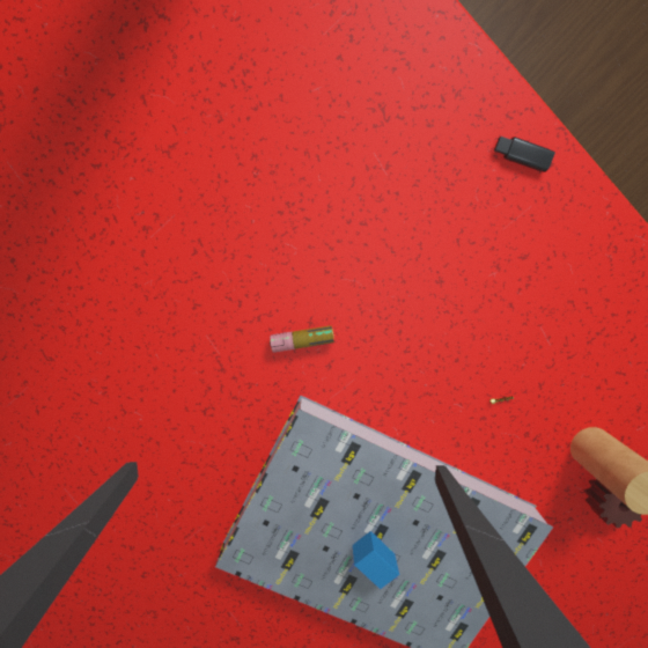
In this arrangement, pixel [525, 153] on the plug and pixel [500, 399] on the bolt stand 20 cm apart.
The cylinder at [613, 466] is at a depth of 32.5 cm.
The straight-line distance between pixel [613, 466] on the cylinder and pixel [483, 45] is 33.4 cm.
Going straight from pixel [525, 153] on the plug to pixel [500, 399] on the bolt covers 20 cm.
